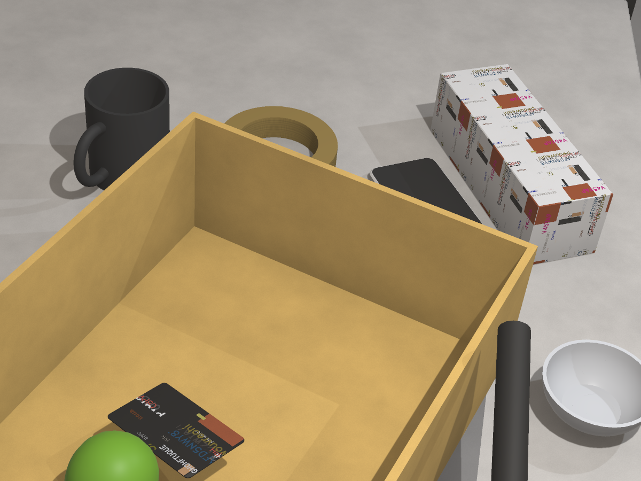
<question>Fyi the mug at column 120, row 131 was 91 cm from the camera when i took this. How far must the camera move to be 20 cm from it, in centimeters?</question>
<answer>71</answer>
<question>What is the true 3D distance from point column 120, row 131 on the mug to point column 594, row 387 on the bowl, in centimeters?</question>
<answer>40.9</answer>
